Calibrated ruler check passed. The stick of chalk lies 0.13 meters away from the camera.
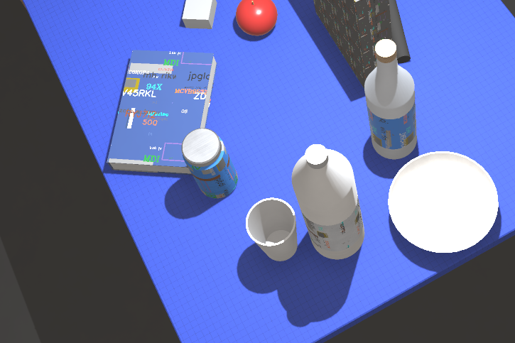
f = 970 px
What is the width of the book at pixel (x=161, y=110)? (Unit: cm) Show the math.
Depth ≈ 168.6 cm
Opposite edges: (121, 102), (206, 121)
Apparent size = √((206 - 121)² + (121 - 102)²) = 87 px
Actual size = depth × apparent size / focal length = 168.6 × 87 / 970 = 15.1 cm
